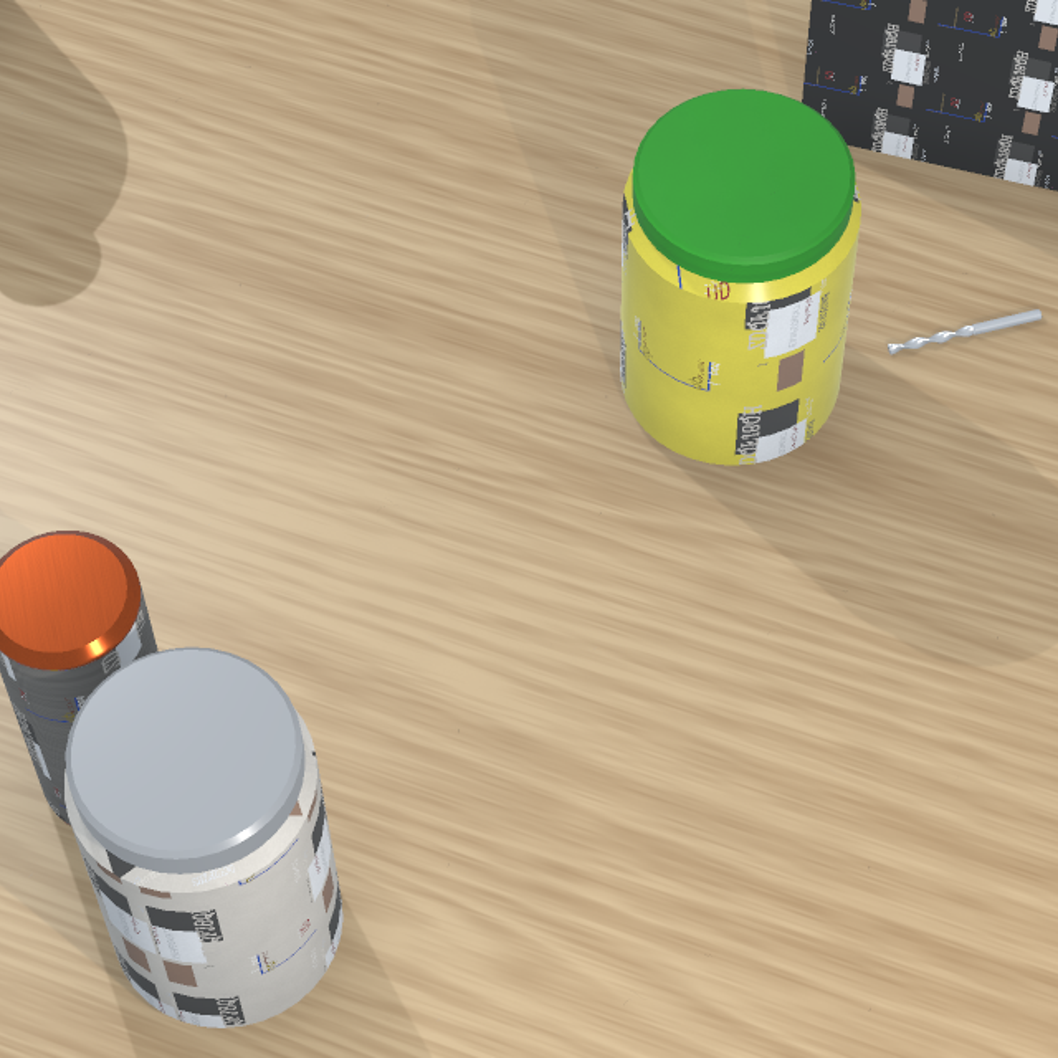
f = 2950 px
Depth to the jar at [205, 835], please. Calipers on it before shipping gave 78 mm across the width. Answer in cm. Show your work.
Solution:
True size ≈ 7.8 cm (from the question)
Edge pixels: (86, 867), (325, 807)
Size in the image = √((325 - 86)² + (867 - 807)²) = 246 px
Depth = focal length × true size / size in the image = 2950 × 7.8 / 246 = 93.5 cm
